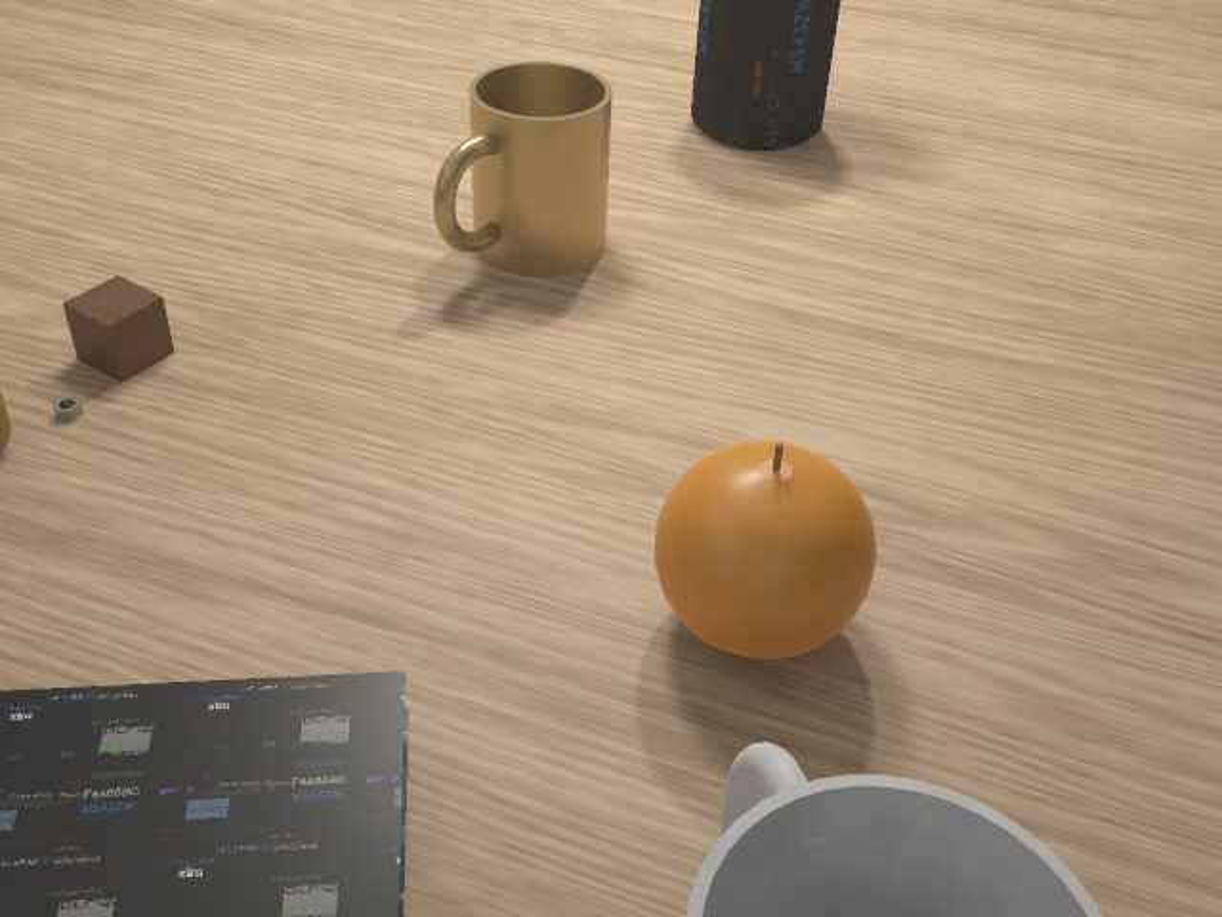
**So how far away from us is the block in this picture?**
roughly 538 millimetres

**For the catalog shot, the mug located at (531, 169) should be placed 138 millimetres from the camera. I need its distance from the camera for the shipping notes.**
roughly 594 millimetres

